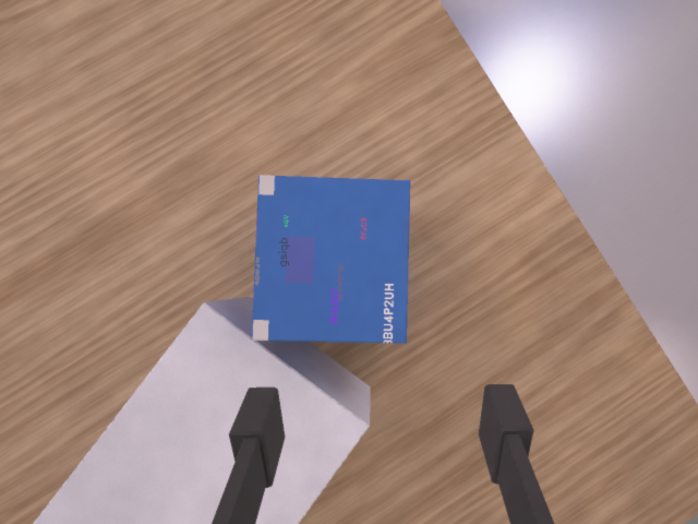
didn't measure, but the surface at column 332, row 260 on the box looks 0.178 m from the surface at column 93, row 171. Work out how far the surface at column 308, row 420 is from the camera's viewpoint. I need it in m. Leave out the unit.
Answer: 0.214
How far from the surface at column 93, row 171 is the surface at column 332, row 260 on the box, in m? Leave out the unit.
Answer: 0.222
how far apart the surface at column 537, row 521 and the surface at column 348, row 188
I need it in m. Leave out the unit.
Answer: 0.162
